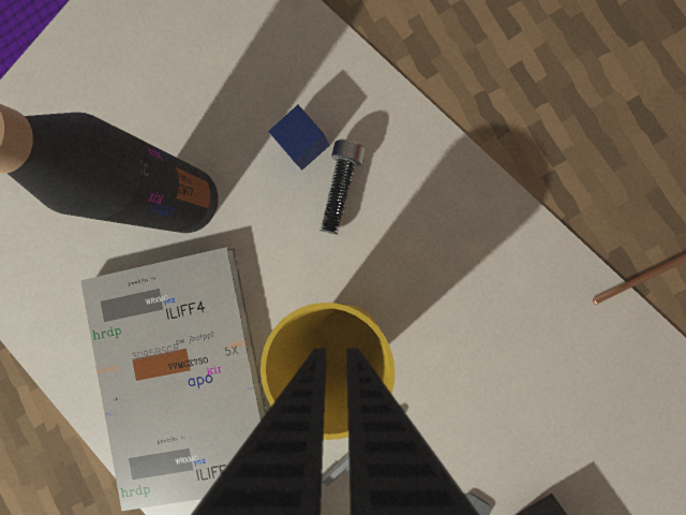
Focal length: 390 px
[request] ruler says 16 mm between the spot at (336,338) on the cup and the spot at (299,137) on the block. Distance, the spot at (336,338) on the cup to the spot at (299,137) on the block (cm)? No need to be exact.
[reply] Roughly 16 cm. The 16 mm figure must have the wrong number or unit.
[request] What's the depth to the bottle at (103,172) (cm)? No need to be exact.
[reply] around 21 cm
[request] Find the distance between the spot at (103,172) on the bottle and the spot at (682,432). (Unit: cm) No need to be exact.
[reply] around 42 cm
